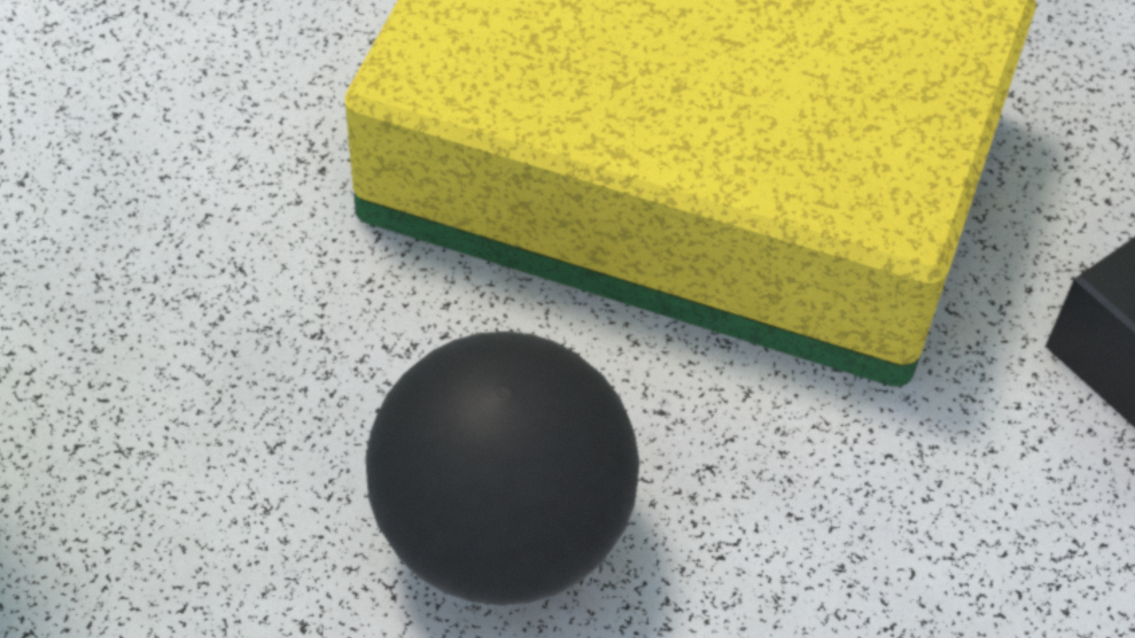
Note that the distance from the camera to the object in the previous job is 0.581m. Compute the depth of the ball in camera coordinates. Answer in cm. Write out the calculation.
Real size: about 4.1 cm
Edges: (367, 453), (637, 483)
Apparent size = sqrt((637 - 367)^2 + (483 - 453)^2) = 272 px
Focal length: about 1980 px
Depth = focal length * real size / apparent size = 1980 * 4.1 / 272 = 29.8 cm
